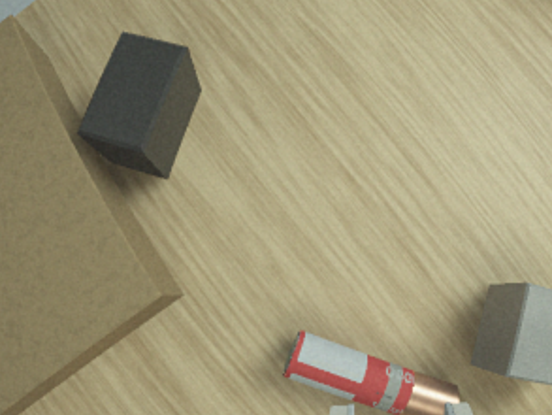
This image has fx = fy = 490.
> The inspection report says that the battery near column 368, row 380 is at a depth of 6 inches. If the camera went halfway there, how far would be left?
3 inches.
